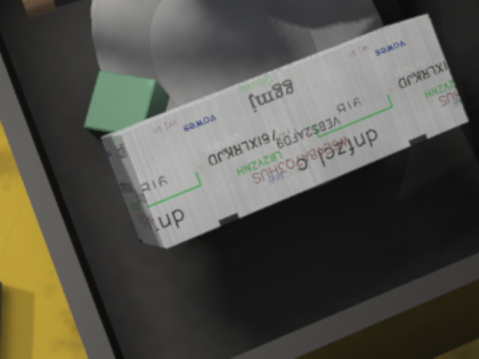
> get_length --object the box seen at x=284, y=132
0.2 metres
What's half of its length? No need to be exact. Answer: 0.1 metres
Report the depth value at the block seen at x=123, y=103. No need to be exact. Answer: 0.84 metres
